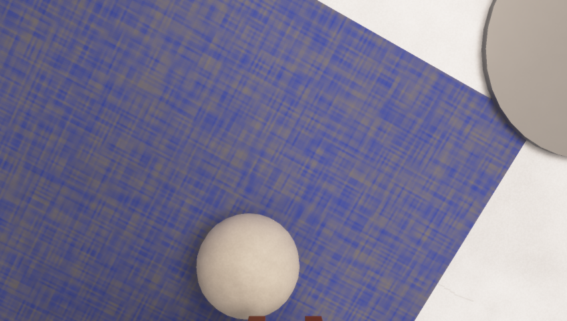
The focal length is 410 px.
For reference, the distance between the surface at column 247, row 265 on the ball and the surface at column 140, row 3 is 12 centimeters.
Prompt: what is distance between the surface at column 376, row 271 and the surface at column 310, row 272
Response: 3.1 centimeters

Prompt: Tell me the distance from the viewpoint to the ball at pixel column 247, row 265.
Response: The depth is 15.2 centimeters.

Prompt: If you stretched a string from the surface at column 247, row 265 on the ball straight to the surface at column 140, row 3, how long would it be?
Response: According to the information above, 12 centimeters.

